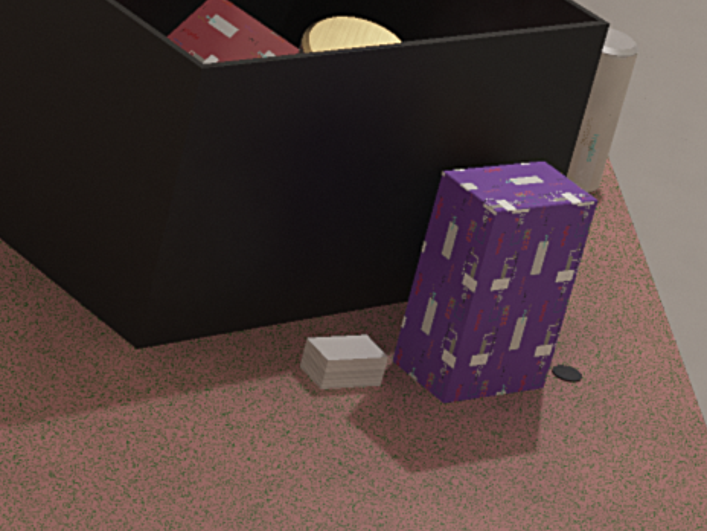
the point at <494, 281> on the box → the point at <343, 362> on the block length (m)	0.12
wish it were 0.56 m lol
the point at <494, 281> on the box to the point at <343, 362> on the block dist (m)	0.12
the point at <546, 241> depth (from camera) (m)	2.48
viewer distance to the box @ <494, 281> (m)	2.47
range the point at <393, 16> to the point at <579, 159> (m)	0.2
